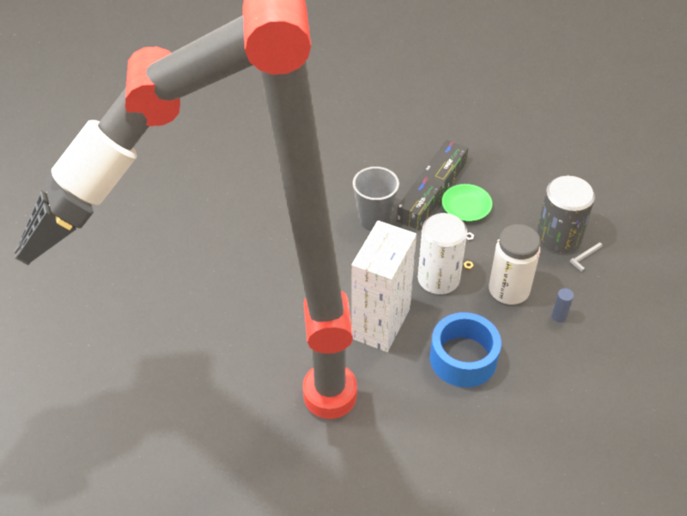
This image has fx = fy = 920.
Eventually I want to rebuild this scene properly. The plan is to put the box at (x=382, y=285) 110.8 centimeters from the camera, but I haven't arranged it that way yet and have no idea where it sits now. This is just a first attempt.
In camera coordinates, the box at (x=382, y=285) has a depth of 124.4 centimeters.
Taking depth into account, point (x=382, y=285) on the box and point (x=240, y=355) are 25.9 centimeters apart.
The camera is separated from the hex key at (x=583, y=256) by 146.8 centimeters.
